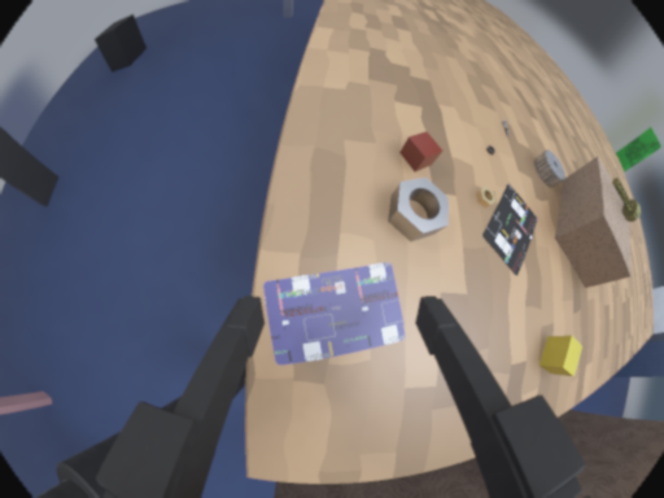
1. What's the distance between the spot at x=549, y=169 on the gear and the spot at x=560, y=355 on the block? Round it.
21 centimetres
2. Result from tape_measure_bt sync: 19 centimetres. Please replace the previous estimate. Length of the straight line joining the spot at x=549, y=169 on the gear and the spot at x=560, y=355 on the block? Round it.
19 centimetres
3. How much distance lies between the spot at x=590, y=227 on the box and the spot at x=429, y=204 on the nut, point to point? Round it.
17 centimetres
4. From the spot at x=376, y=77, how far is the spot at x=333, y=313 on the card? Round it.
22 centimetres
